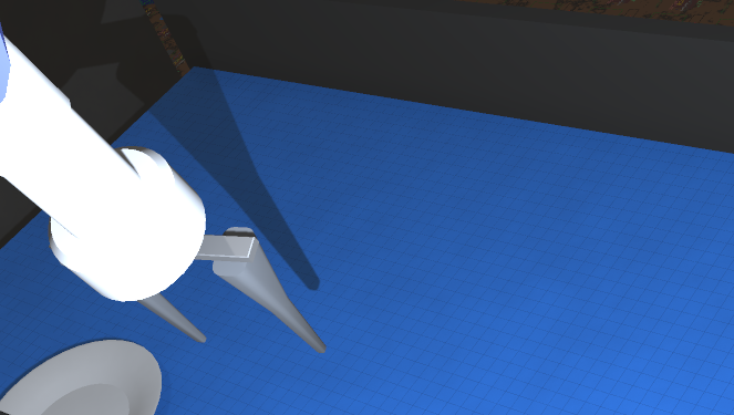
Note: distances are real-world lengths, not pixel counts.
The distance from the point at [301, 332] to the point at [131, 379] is 0.532 m.
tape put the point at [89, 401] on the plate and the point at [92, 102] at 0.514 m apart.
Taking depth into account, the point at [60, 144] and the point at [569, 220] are 0.682 m apart.
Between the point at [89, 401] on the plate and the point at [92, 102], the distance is 0.514 m.
